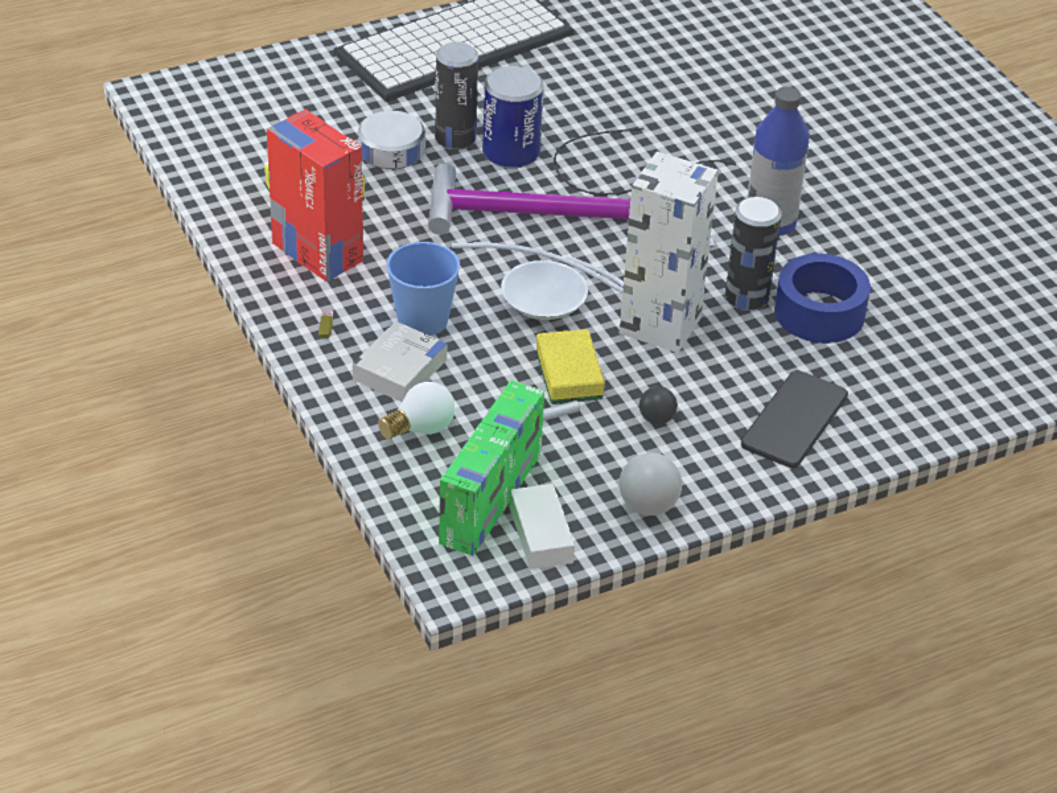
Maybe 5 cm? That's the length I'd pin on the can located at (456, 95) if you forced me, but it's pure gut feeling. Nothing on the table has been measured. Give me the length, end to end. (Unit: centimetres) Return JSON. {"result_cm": 14}
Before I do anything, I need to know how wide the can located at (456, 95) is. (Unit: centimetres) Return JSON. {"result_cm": 5}
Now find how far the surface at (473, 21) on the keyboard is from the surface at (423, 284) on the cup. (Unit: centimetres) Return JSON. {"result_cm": 58}
